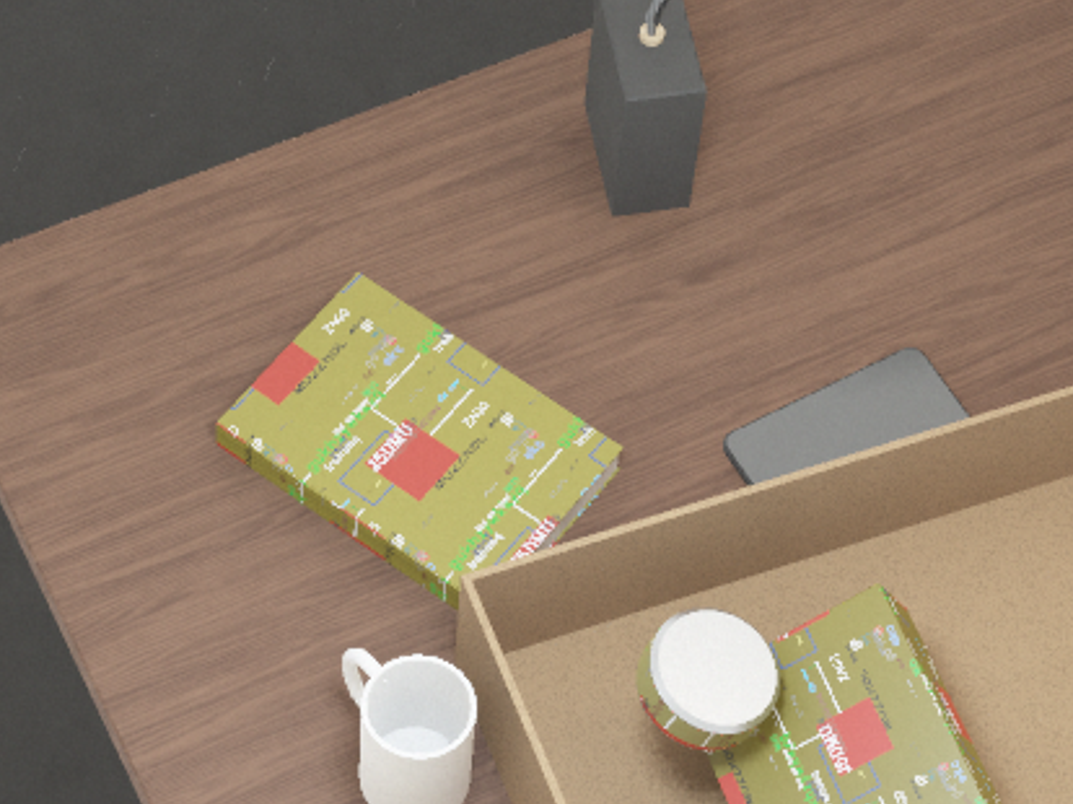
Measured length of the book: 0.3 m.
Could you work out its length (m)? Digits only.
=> 0.3
